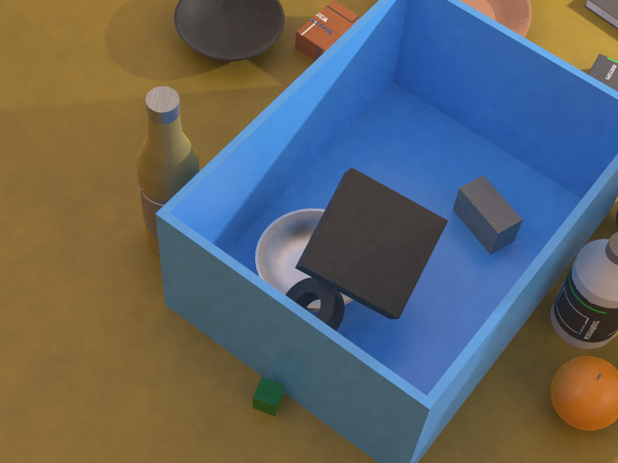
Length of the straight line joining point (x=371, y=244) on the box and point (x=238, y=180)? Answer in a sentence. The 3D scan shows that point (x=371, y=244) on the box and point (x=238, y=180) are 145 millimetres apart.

It's 145 millimetres, as stated.

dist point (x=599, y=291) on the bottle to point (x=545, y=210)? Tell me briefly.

185 millimetres

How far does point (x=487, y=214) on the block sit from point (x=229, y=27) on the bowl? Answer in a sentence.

I get 392 millimetres.

